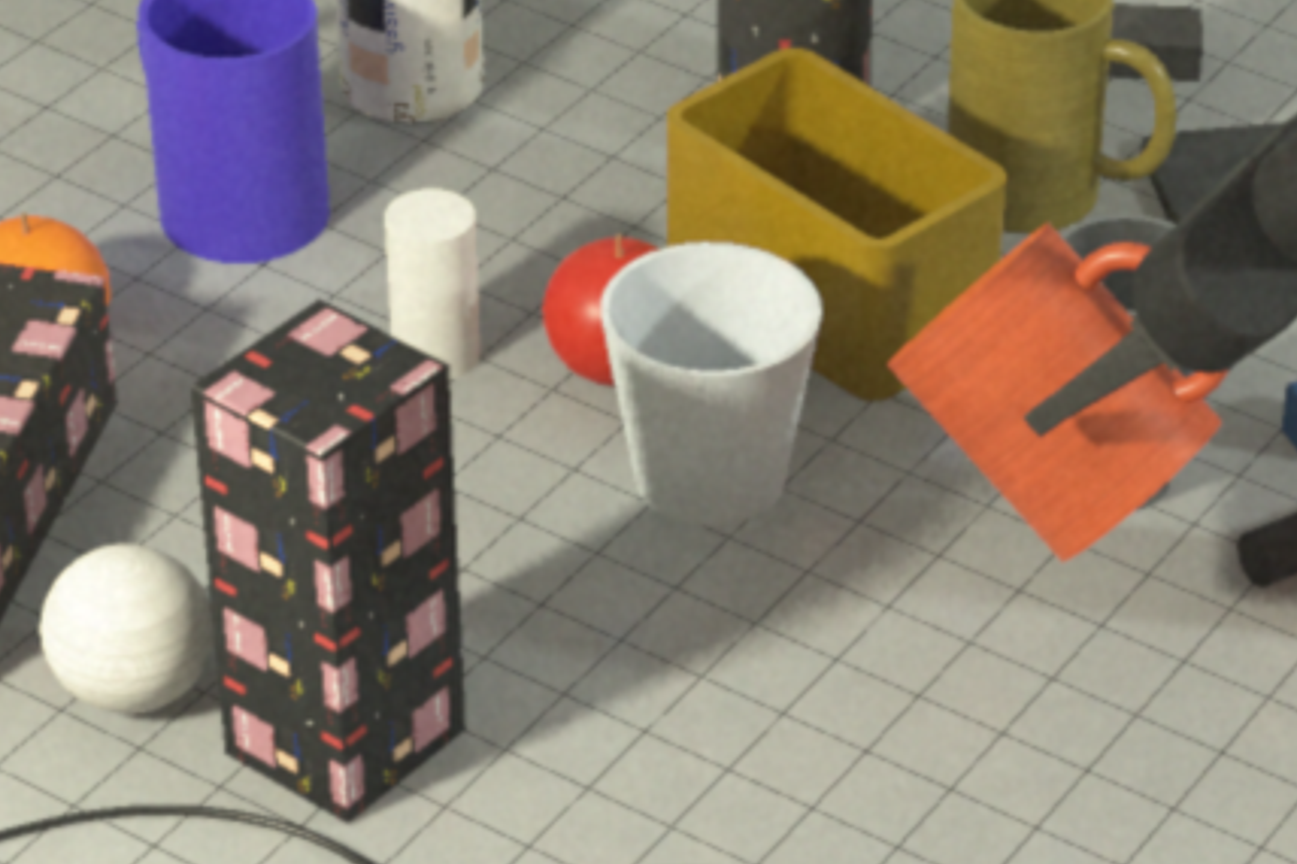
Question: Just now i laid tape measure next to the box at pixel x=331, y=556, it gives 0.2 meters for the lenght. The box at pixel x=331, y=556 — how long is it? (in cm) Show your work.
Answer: Actual span ≈ 20.0 cm (your figure)
So the length is 20.0 cm.
